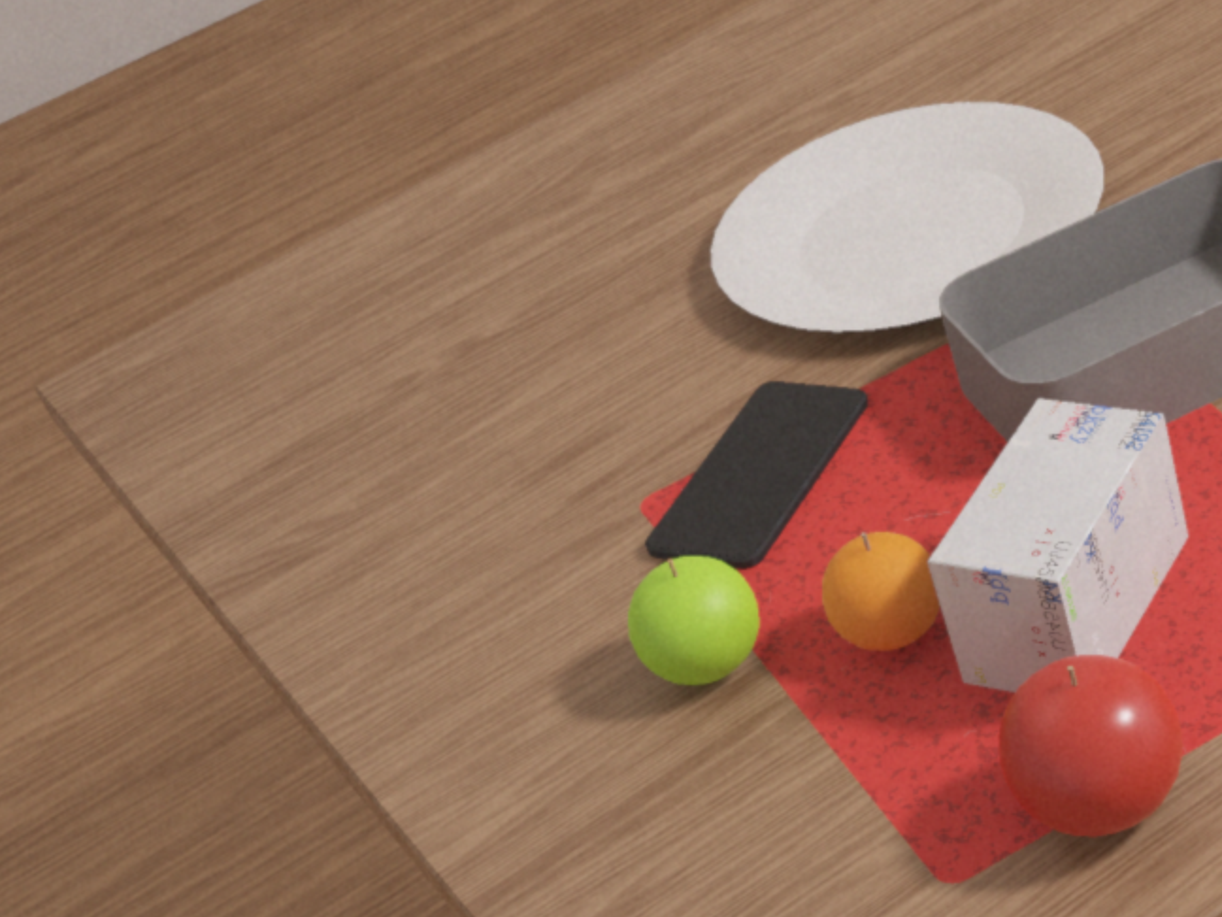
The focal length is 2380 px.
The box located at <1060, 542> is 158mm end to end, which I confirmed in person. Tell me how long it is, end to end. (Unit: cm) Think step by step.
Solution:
Actual size = 15.8 cm, as given
No estimate is needed, so the answer is 15.8 cm.
